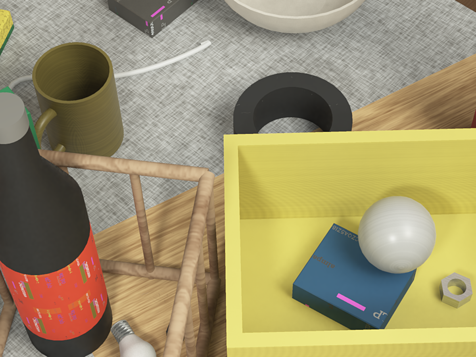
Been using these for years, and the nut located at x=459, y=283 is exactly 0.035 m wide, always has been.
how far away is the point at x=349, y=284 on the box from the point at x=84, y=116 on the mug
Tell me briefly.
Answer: 0.347 m
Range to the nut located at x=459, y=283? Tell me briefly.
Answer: Depth: 1.125 m.
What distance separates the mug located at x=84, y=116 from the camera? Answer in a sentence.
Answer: That's 1.163 m.
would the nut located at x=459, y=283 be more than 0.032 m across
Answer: yes
